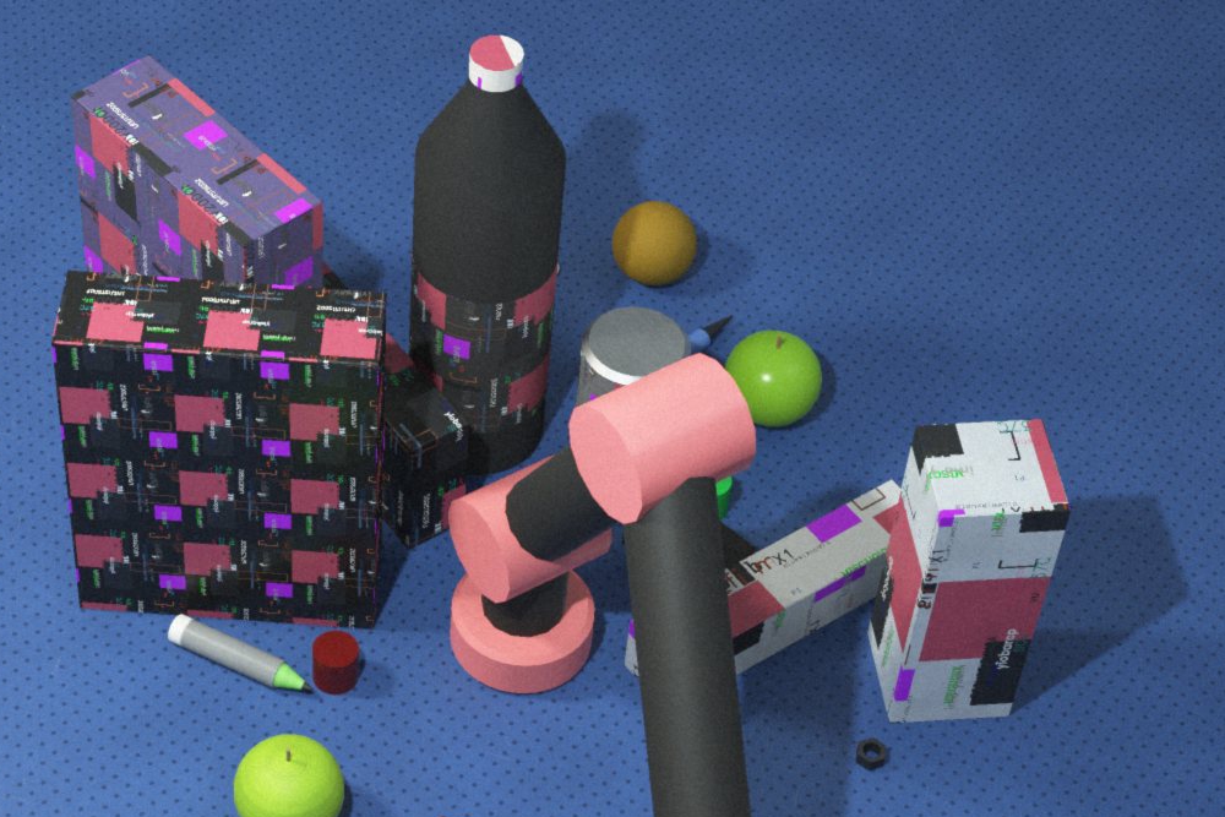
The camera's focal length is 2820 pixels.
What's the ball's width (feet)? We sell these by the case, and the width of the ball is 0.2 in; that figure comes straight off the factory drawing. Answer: That 0.2 in doesn't fit this picture. I'd estimate 0.2 ft.
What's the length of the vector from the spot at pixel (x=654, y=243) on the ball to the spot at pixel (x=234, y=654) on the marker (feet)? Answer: ~1.4 ft.
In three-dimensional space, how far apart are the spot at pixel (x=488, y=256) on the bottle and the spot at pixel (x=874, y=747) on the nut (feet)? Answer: ~1.2 ft.
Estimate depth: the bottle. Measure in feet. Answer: ~5.4 ft.
